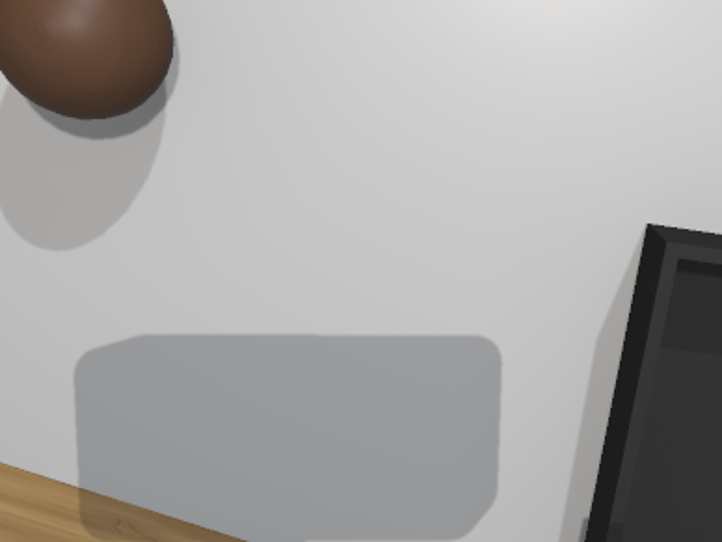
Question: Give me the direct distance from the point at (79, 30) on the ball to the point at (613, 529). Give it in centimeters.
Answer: Just about 16.1 cm.

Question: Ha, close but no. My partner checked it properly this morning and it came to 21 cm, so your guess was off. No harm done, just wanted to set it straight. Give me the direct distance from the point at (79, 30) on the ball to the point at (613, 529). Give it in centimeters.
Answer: It comes to 21 cm.

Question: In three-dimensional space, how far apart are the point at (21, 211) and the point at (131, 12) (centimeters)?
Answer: I get 8.9 cm.

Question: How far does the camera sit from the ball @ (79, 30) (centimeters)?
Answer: 24 cm.

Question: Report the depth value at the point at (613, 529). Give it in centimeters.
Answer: 26.7 cm from the camera.

